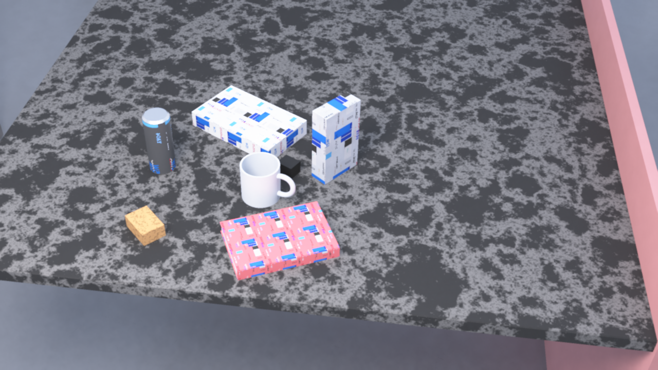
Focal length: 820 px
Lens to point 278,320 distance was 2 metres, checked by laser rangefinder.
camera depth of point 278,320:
2 metres
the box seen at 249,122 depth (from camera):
1.49 metres
